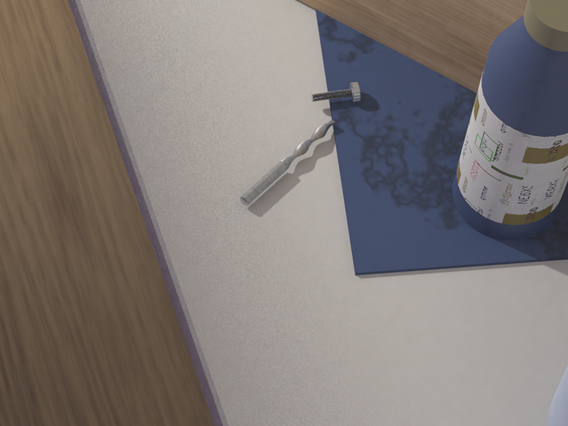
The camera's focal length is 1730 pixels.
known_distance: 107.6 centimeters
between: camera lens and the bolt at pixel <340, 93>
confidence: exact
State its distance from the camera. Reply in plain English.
In camera coordinates, the bolt at pixel <340, 93> has a depth of 107.6 centimeters.
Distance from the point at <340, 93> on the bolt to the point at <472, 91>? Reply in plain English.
The segment joining the point at <340, 93> on the bolt and the point at <472, 91> has a length of 8.6 centimeters.
